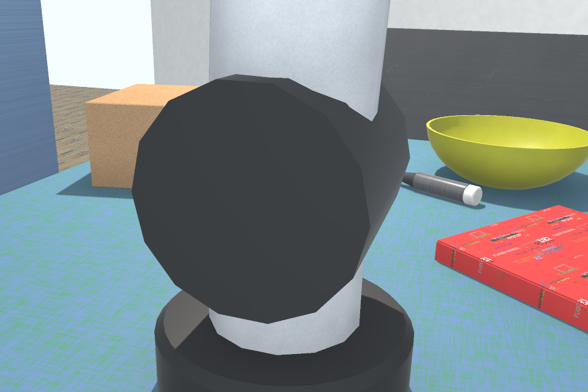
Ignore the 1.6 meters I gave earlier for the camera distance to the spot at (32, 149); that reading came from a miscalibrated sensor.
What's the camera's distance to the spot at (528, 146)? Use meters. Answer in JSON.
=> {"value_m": 0.64}
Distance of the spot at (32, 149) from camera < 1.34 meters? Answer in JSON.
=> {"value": true}
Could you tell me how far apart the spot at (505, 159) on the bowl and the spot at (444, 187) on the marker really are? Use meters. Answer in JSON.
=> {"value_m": 0.06}
